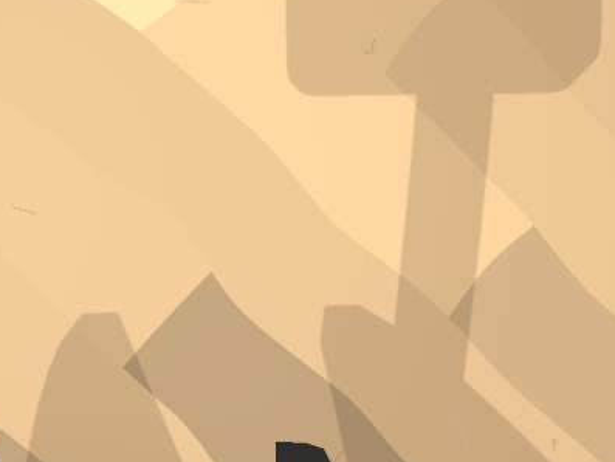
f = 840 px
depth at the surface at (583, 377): 18 centimeters.
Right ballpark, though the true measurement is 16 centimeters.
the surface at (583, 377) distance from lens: 16 centimeters.
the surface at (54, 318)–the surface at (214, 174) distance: 4 centimeters.
